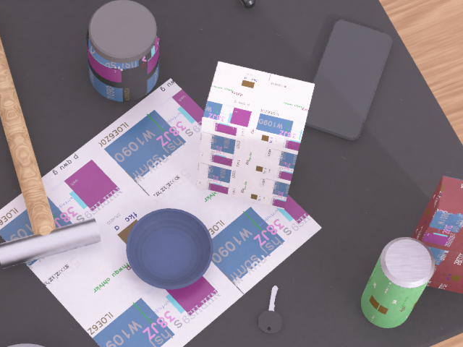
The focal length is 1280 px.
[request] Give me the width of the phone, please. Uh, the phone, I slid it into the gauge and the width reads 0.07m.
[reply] 0.07m
